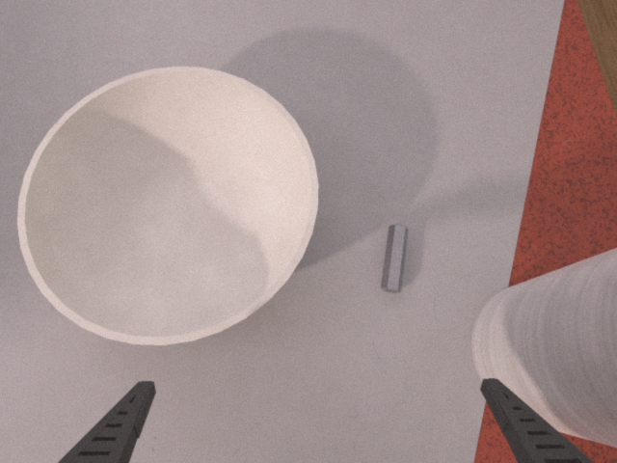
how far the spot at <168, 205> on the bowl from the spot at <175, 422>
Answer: Somewhere around 10.3 cm.
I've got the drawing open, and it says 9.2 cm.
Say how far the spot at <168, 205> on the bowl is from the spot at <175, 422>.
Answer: Based on your figure, 9.2 cm.
